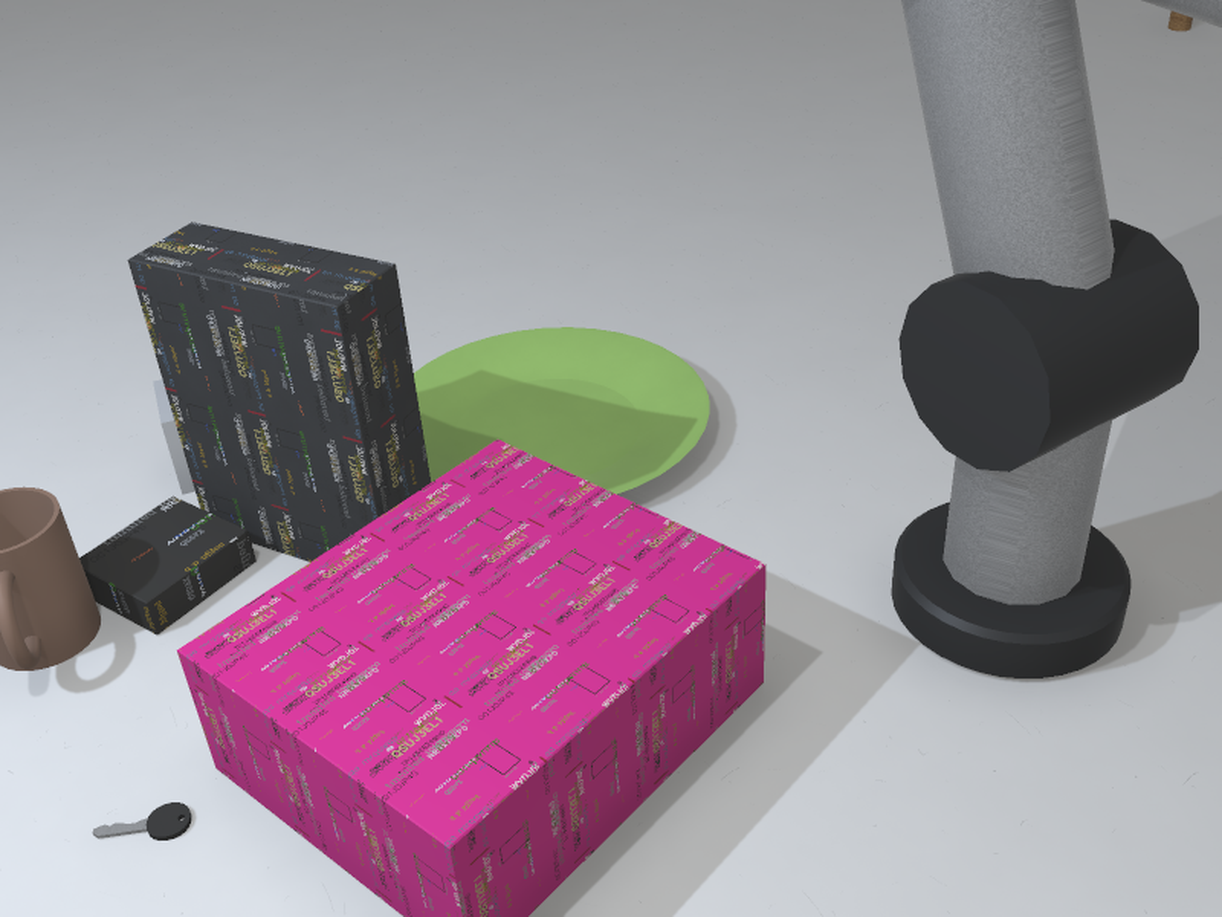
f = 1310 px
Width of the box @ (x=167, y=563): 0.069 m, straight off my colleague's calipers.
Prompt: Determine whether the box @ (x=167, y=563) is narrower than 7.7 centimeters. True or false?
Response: true

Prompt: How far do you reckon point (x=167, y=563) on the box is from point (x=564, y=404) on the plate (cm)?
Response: 24.3

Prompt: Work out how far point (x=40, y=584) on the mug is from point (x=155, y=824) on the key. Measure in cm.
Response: 13.1

